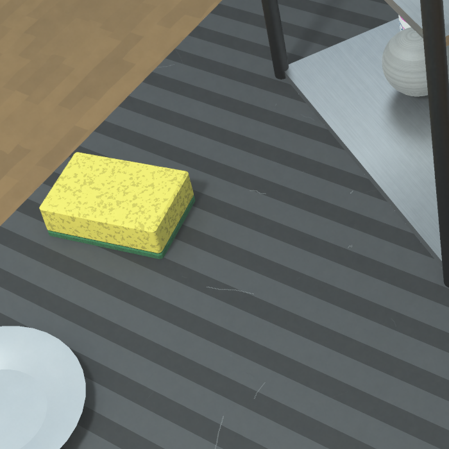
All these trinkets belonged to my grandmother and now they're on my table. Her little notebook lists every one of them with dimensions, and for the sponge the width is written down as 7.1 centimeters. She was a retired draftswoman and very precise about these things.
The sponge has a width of 7.1 centimeters.
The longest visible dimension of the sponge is 10.8 centimeters.
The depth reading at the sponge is 103.1 centimeters.
